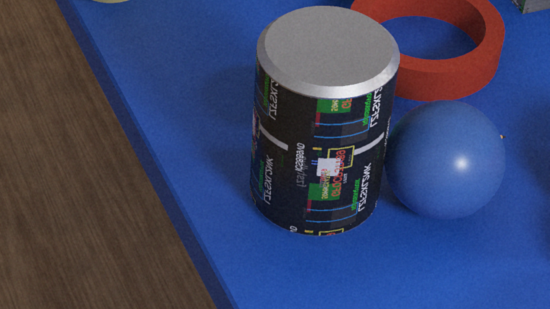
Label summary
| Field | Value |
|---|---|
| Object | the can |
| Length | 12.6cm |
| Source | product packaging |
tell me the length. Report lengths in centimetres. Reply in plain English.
12.6cm, as you mentioned.
